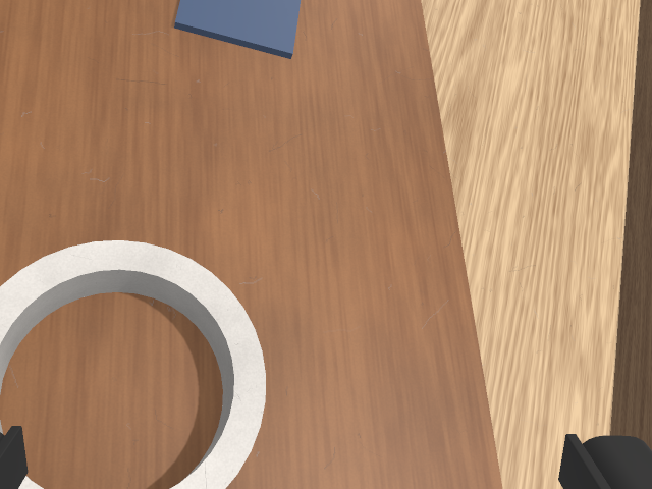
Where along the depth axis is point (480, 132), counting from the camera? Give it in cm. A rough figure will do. approx. 34 centimetres
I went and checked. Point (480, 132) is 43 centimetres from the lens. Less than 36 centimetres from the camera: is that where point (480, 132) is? no
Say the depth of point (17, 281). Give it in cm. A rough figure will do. approx. 28 centimetres
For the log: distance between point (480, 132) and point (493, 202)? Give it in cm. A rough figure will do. approx. 5 centimetres
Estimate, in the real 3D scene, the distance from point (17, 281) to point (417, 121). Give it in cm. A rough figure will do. approx. 24 centimetres
